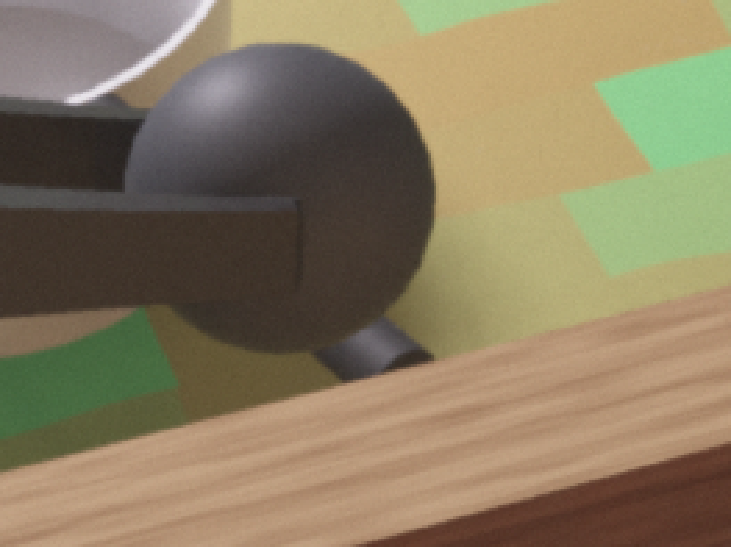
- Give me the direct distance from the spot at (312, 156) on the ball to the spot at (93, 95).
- 339 mm.
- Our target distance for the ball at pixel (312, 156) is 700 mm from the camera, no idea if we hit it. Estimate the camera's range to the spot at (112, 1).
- 879 mm.
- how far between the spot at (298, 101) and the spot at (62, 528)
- 165 mm.
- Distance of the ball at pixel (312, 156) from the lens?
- 370 mm.
